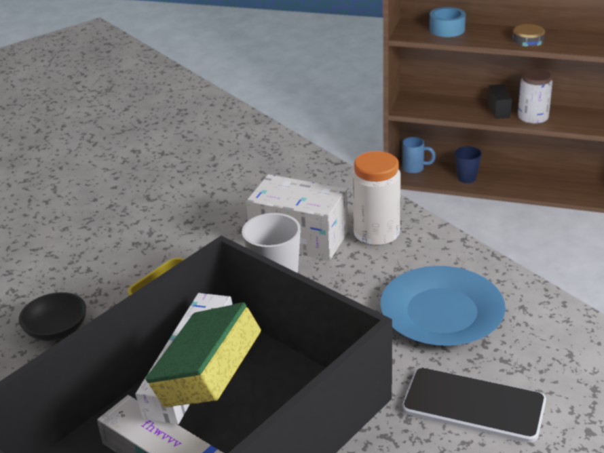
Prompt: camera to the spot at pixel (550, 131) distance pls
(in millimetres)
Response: 2599

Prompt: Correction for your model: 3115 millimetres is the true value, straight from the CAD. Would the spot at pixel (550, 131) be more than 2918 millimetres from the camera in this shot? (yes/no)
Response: yes

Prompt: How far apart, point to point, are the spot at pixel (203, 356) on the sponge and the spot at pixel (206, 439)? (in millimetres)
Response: 176

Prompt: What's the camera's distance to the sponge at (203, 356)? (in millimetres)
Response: 1120

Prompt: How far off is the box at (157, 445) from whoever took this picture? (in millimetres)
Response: 1176

